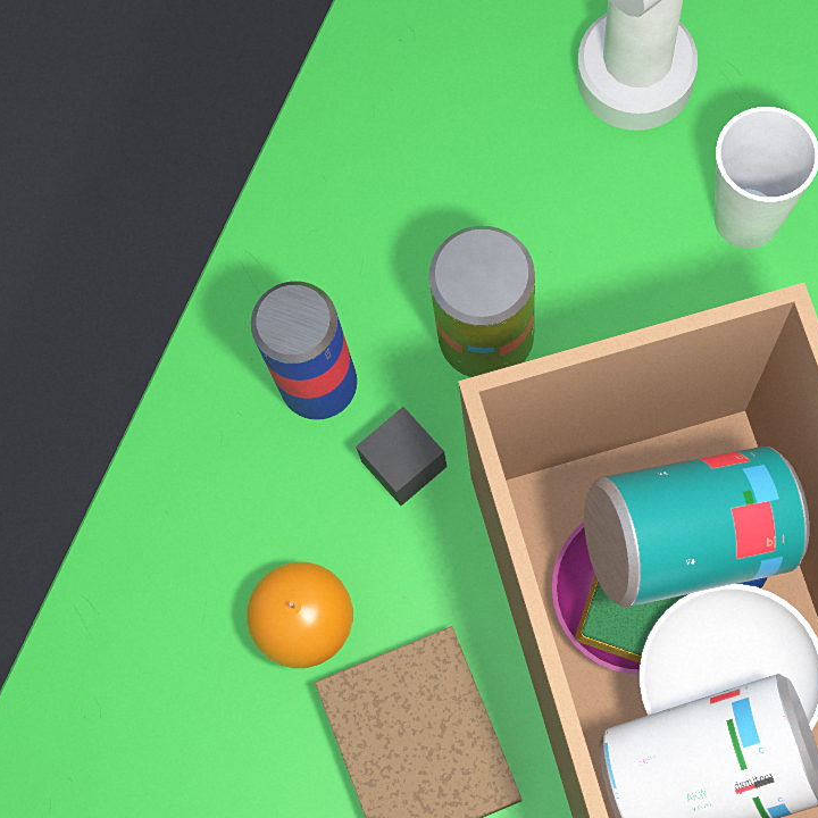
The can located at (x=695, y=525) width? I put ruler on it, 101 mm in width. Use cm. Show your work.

Actual size = 10.1 cm, as given
So the width is 10.1 cm.
